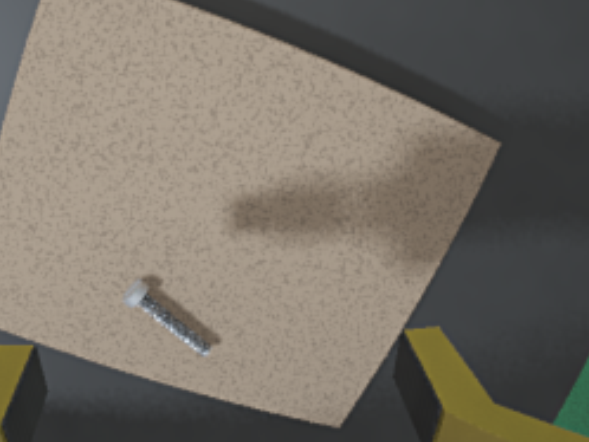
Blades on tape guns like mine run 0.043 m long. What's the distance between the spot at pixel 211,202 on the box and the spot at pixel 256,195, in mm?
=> approx. 17 millimetres
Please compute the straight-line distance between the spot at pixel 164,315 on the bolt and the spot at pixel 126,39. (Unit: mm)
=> approx. 104 millimetres
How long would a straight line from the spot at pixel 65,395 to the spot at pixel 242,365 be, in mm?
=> approx. 105 millimetres
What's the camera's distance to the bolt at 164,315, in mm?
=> approx. 206 millimetres
